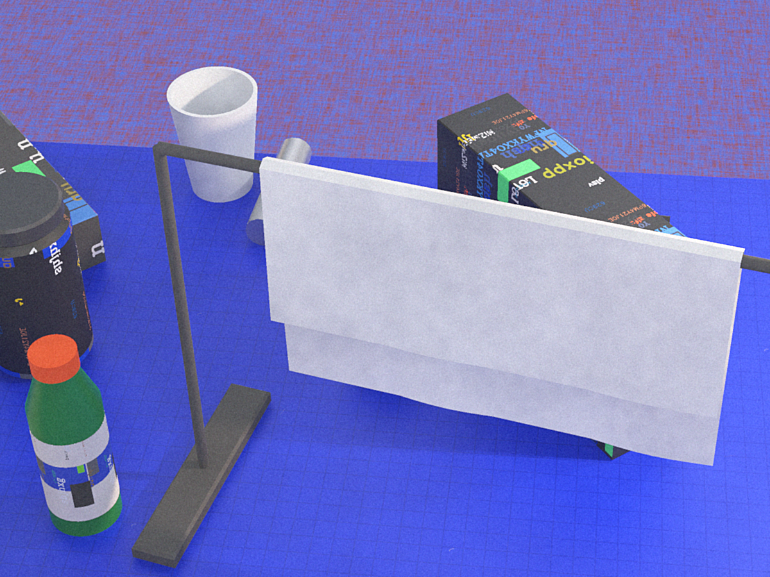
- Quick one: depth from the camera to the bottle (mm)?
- roughly 1017 millimeters
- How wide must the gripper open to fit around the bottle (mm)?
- roughly 46 millimeters
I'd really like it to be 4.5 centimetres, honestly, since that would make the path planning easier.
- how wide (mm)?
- roughly 46 millimeters
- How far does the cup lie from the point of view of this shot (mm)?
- roughly 1284 millimeters
